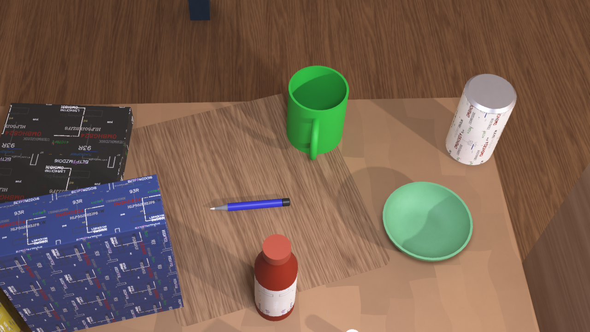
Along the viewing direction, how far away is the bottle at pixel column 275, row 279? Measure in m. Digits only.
0.76

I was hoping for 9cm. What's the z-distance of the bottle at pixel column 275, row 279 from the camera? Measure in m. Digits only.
0.76

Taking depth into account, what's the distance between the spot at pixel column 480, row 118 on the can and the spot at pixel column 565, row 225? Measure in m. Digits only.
0.551

